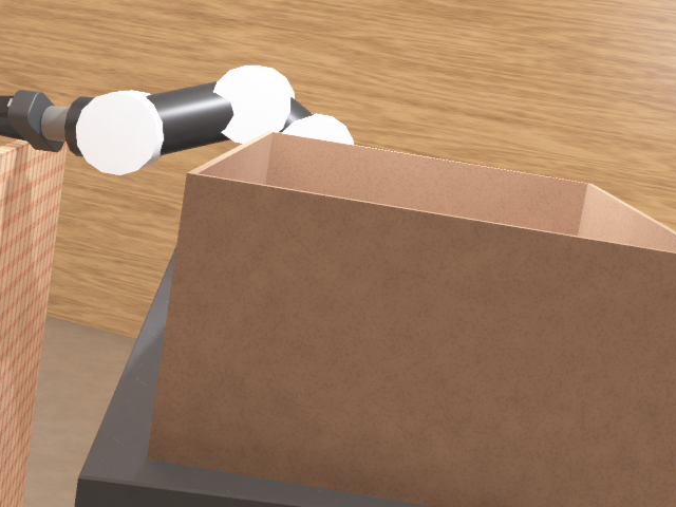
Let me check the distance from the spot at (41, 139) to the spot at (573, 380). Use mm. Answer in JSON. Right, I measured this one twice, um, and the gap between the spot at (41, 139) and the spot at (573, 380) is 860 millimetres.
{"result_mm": 860}
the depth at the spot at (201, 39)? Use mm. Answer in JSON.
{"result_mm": 3697}
